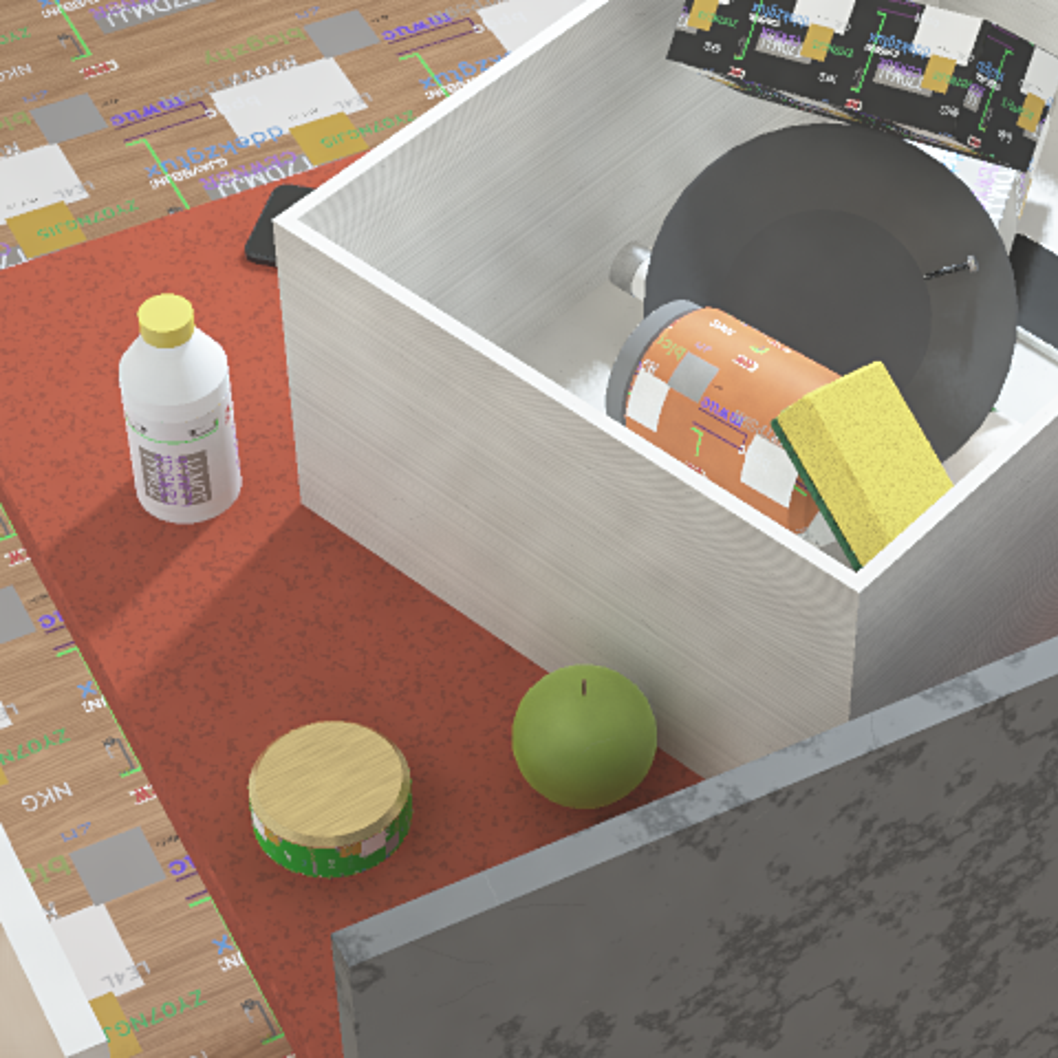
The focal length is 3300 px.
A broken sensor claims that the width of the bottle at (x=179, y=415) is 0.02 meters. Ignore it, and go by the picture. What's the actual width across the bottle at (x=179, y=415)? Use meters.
Around 0.06 meters, I'd say.
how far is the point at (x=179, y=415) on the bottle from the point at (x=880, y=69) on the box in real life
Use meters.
About 0.43 meters.
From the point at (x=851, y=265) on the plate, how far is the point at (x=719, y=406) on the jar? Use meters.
Looks like 0.19 meters.
